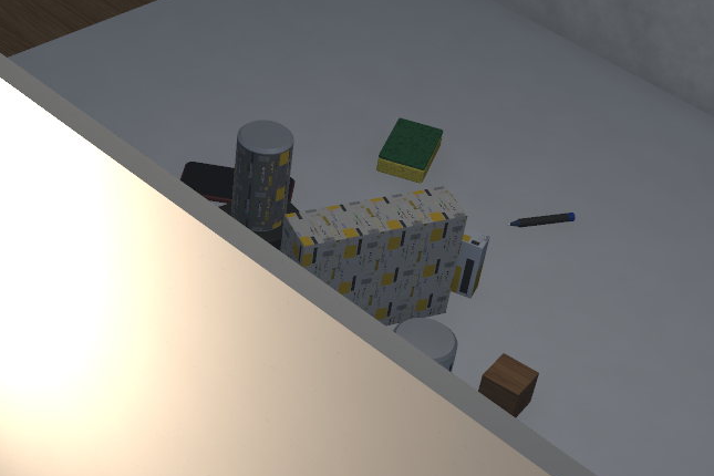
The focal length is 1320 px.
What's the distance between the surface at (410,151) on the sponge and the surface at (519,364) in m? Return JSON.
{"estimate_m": 0.45}

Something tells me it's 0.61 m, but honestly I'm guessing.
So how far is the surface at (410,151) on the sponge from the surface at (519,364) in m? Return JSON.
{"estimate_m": 0.45}

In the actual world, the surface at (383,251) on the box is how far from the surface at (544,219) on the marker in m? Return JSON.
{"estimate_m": 0.36}

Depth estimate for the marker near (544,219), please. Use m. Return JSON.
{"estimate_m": 1.82}

